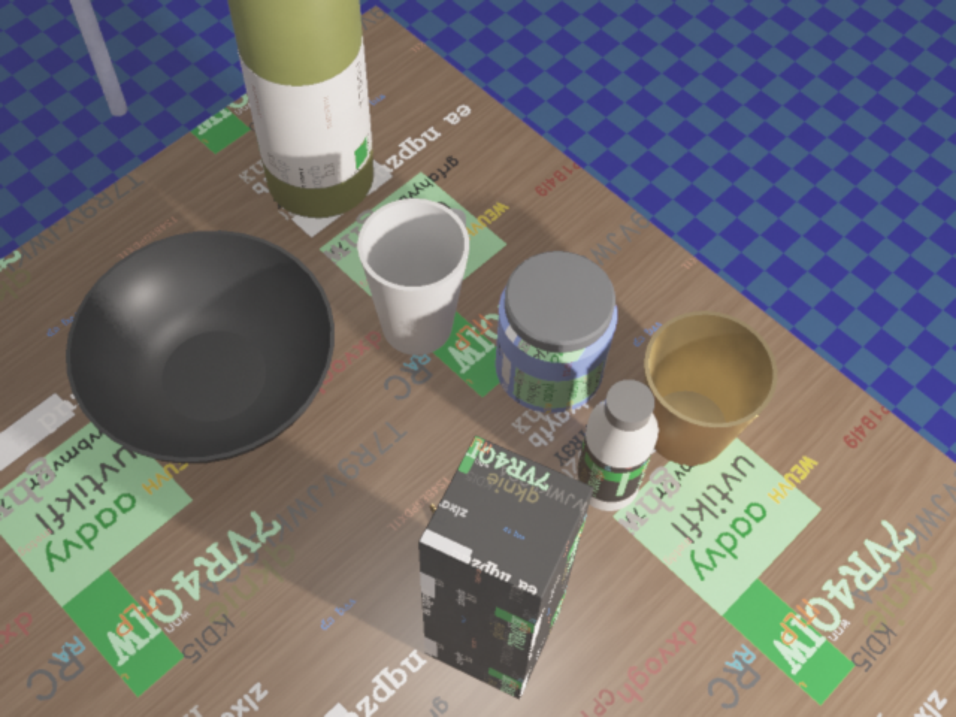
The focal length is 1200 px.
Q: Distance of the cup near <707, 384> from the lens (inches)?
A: 34.6 in
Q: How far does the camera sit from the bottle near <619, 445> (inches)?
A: 30.1 in
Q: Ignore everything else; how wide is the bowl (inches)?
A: 7.3 in
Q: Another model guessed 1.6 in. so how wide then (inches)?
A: 7.3 in
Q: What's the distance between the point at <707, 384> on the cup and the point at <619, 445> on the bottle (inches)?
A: 5.6 in
